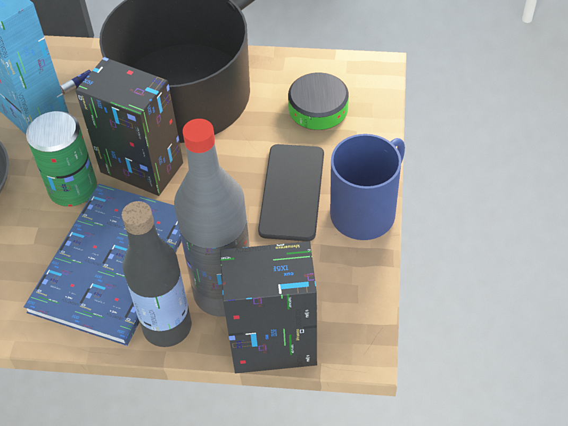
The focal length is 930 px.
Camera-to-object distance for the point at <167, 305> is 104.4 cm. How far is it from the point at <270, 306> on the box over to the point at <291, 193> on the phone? About 28.9 cm.
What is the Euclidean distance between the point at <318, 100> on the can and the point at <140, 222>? About 43.4 cm.
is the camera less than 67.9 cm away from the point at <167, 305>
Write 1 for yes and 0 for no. 0
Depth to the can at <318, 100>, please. About 129.3 cm.
